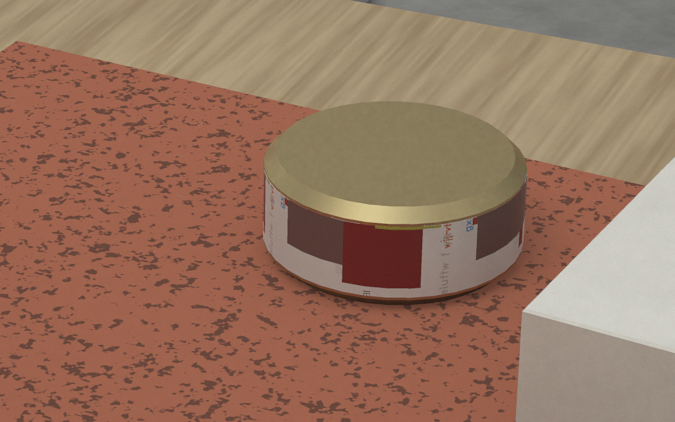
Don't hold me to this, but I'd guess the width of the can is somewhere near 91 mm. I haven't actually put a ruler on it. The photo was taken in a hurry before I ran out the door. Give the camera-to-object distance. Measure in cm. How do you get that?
Physical span ≈ 8.4 cm
Edges: (263, 201), (525, 204)
Span in pixels = sqrt((525 - 263)^2 + (204 - 201)^2) = 262 px
Focal length ≈ 2840 px
Depth = focal length * physical span / span in pixels = 2840 * 8.4 / 262 = 91.1 cm
